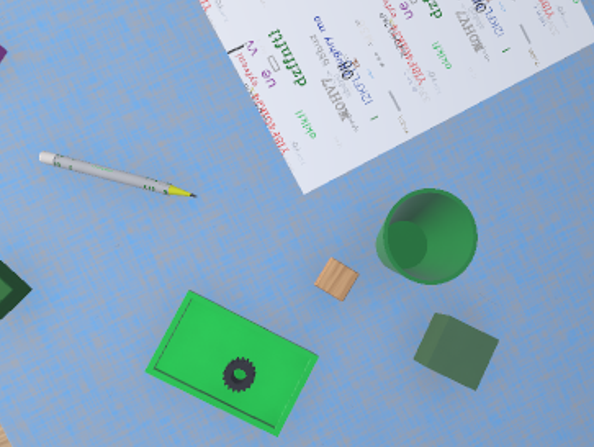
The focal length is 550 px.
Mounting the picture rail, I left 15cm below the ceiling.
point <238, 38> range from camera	47.1cm
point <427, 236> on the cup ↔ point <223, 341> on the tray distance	18.7cm
